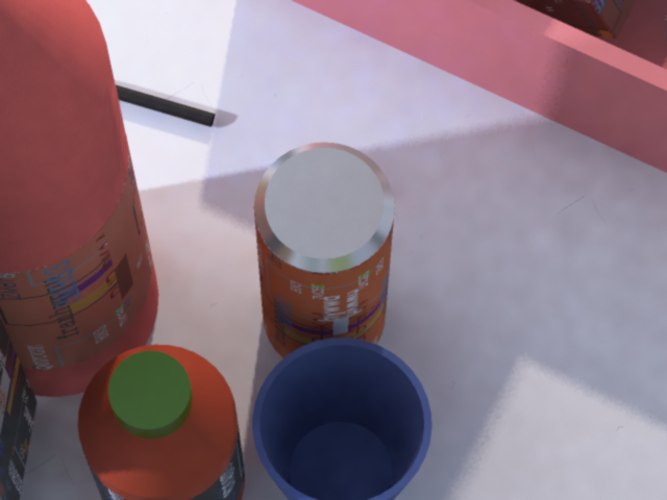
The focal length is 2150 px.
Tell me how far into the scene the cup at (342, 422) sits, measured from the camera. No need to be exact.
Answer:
91 cm.
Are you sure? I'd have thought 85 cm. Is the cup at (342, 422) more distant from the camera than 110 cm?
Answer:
No.
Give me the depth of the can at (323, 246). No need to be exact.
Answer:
80 cm.
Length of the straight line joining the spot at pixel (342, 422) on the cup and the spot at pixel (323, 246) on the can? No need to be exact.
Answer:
13 cm.
